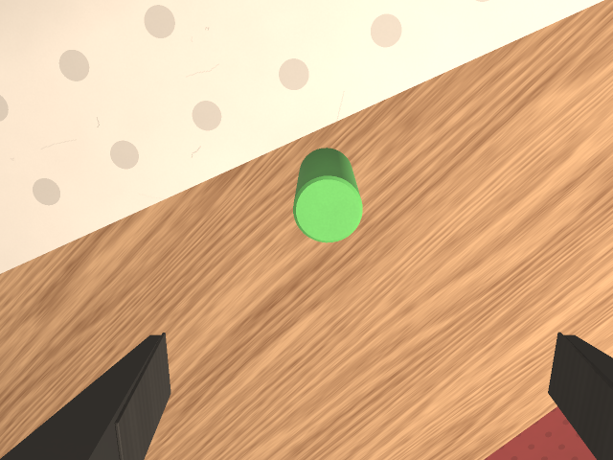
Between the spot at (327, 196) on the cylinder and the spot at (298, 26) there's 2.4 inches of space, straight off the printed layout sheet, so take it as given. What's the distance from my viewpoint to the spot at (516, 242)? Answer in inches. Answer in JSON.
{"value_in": 7.2}
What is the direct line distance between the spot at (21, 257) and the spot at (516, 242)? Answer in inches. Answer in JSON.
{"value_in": 6.9}
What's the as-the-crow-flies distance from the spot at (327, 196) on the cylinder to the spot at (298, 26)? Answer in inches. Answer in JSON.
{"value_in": 2.4}
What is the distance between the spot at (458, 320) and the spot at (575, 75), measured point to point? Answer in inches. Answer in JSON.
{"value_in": 3.6}
